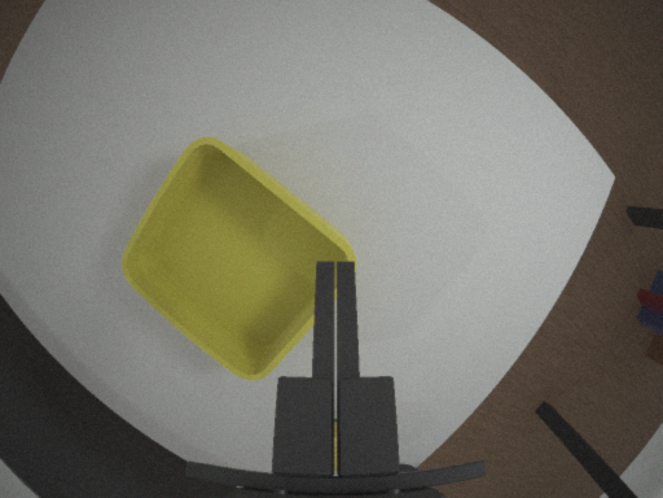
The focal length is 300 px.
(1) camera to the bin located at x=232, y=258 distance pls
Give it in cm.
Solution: 32.9
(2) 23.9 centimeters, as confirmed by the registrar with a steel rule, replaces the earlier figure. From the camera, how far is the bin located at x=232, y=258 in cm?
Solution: 23.9
